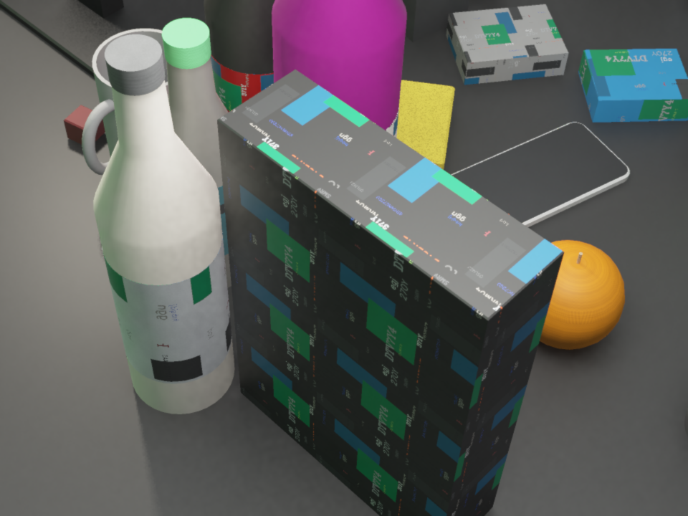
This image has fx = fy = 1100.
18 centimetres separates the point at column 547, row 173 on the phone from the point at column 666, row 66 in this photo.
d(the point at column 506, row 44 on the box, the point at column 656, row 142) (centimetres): 17.3
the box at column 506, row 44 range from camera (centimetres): 107.2
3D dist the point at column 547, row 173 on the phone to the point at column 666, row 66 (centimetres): 18
